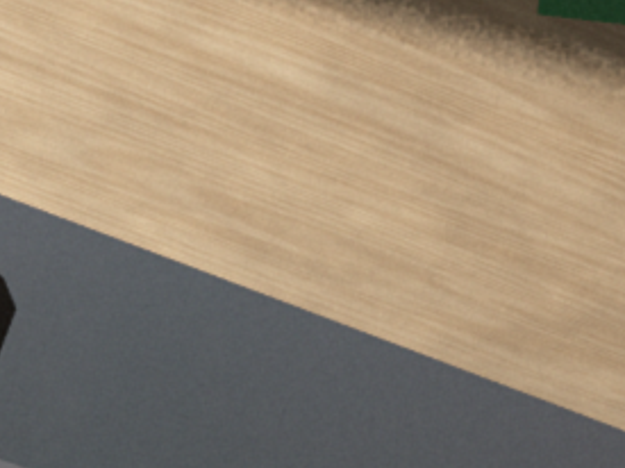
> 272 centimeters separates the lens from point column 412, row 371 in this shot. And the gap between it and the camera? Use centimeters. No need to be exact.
272 centimeters.
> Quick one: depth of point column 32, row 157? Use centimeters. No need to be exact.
39 centimeters.
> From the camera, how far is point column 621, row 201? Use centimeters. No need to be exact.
30 centimeters.
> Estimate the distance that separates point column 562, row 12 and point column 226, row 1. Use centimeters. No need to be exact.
11 centimeters.
